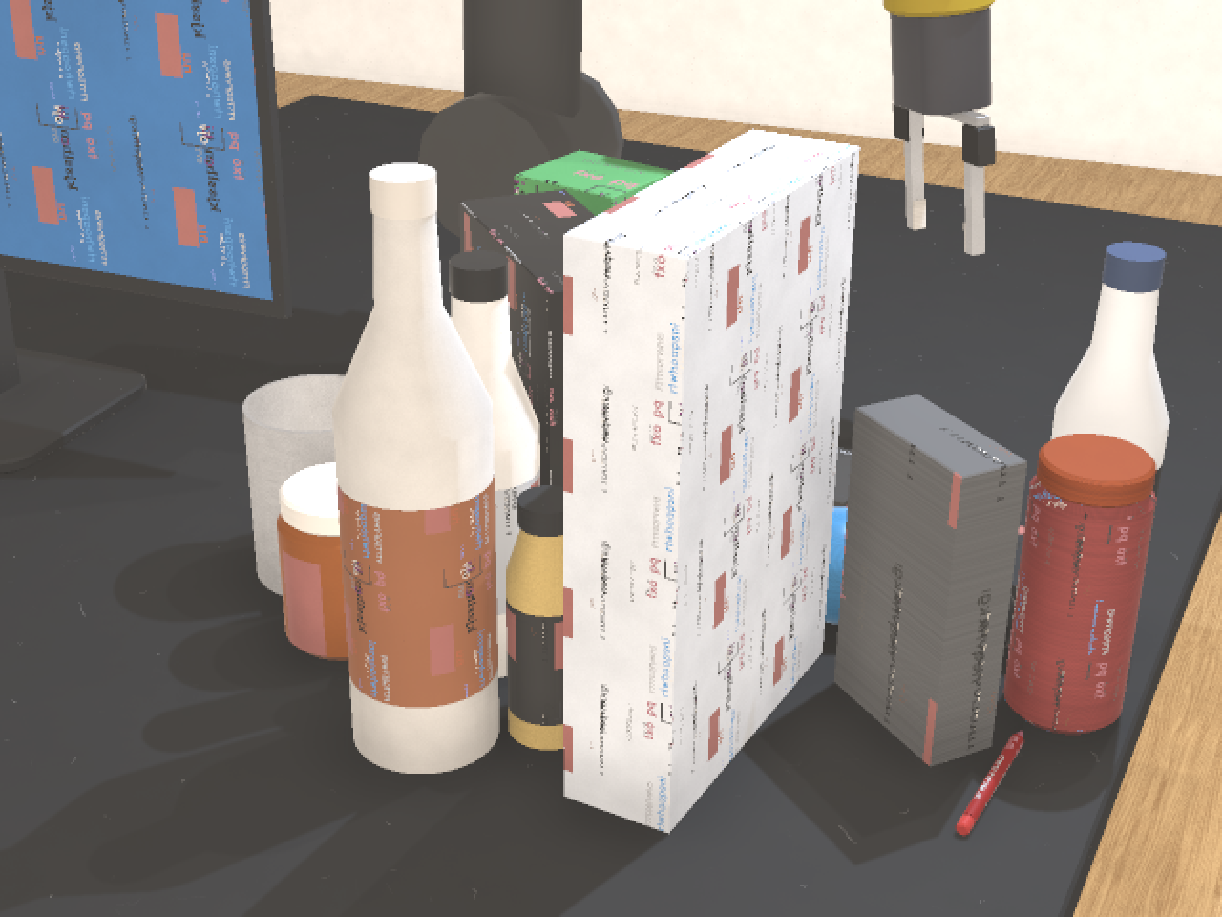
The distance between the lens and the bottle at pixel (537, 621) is 0.88 meters.
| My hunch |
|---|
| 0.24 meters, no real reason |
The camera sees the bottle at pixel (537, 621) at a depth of 0.88 meters.
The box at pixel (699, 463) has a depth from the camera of 0.79 meters.
